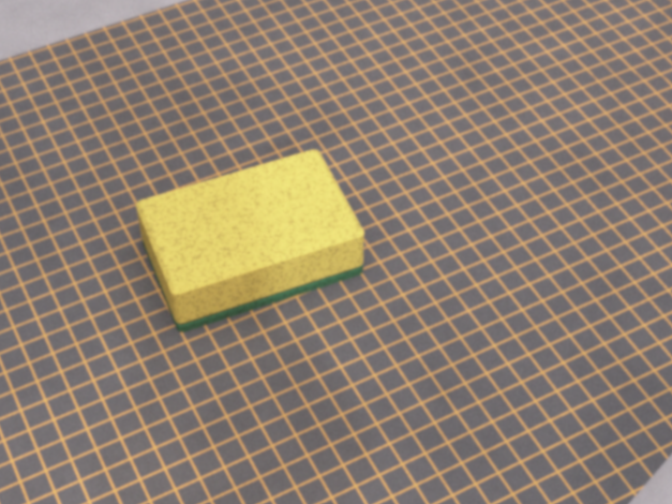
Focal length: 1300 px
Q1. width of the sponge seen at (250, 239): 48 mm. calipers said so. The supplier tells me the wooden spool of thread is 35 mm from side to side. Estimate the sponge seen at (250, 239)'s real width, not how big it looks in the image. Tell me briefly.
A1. 48 mm

